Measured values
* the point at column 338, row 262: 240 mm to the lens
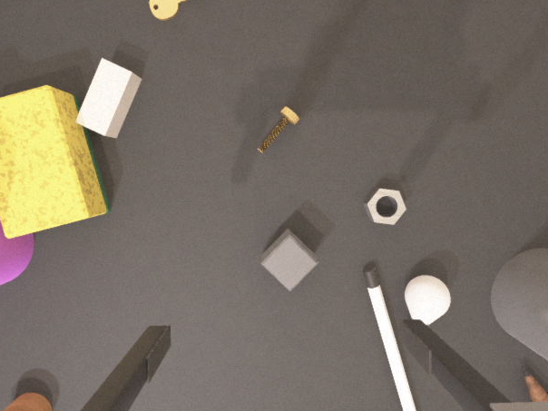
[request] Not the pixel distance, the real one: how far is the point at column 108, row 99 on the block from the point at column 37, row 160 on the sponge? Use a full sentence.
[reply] The segment joining the point at column 108, row 99 on the block and the point at column 37, row 160 on the sponge has a length of 53 mm.
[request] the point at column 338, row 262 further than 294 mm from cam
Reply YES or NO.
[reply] NO.
